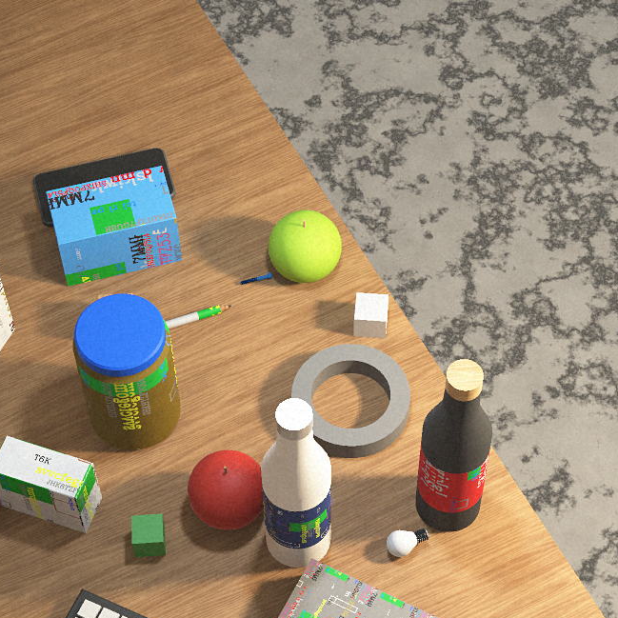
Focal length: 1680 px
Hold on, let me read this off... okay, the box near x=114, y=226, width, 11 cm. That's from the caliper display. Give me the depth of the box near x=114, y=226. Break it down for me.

True size ≈ 11.0 cm, as given
Opposite edges: (57, 238), (174, 212)
Apparent size = √((174 - 57)² + (238 - 212)²) = 120 px
Depth = focal length × true size / apparent size = 1680 × 11.0 / 120 = 154.0 cm
